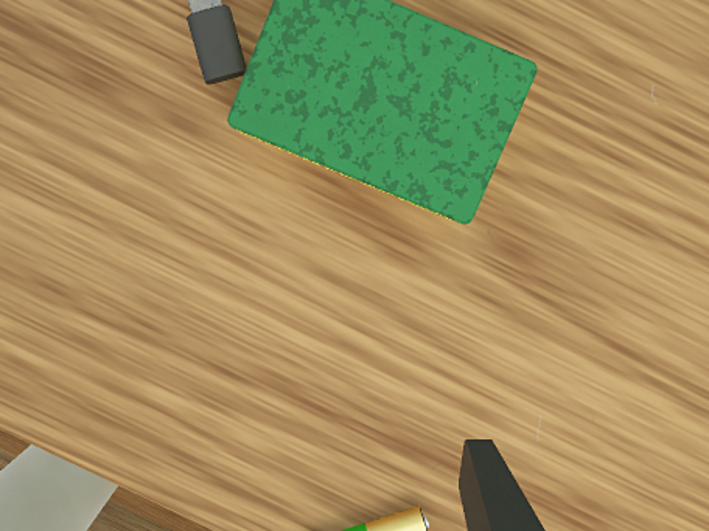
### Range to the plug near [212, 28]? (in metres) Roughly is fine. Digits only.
0.33

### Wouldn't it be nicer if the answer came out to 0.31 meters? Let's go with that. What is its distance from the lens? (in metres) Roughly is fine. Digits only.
0.33

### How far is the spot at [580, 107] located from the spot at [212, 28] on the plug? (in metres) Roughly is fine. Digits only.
0.14

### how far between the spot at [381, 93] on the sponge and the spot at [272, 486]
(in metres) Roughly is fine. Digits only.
0.16

